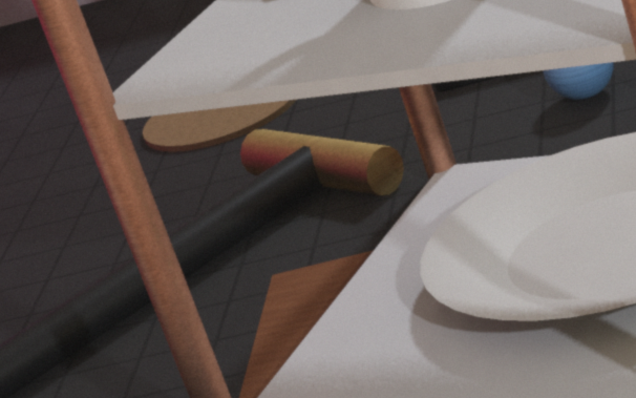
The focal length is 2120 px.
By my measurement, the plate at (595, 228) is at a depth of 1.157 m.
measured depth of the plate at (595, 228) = 1.157 m
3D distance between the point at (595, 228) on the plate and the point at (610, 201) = 0.031 m
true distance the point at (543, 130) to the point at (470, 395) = 0.327 m
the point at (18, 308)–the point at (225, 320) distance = 0.175 m
